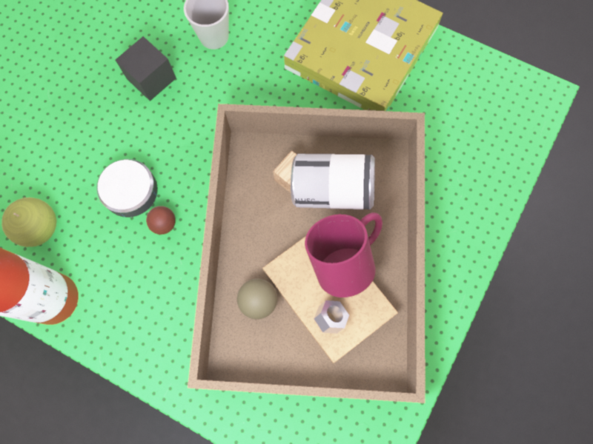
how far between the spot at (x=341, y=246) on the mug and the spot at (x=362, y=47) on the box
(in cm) 32.4
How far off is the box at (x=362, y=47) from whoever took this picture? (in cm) 87.8
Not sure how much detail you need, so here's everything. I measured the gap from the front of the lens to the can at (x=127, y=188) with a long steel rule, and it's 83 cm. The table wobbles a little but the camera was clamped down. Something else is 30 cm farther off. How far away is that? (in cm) 113
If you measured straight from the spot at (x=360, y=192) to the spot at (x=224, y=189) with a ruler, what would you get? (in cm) 22.5
